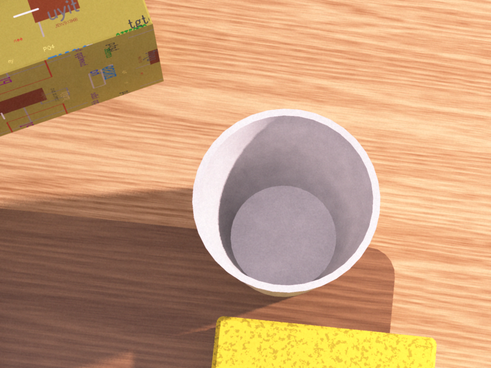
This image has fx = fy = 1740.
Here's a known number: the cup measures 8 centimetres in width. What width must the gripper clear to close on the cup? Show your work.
True size ~ 8.0 cm (given)
Answer: 8.0 cm
